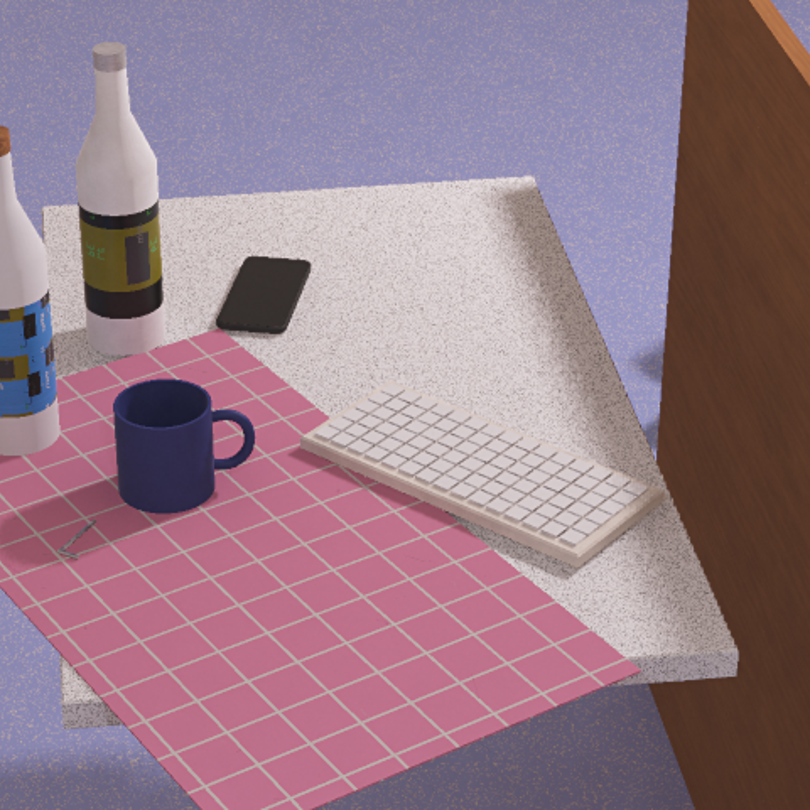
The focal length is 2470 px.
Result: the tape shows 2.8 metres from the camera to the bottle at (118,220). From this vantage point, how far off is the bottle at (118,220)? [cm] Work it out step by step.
Distance from the camera = 280.0 cm (given)
There's nothing to calculate: the depth is 280.0 cm.
